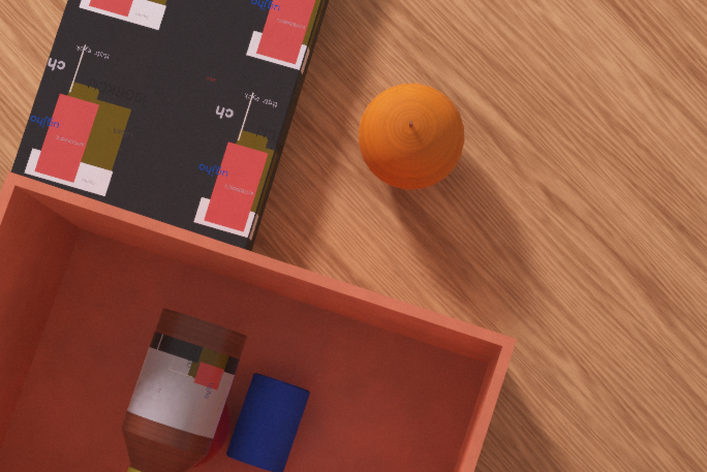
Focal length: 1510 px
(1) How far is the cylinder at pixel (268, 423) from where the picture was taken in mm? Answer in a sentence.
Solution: It's 959 mm away.
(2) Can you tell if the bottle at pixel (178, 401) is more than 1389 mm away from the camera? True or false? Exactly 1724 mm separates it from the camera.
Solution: true
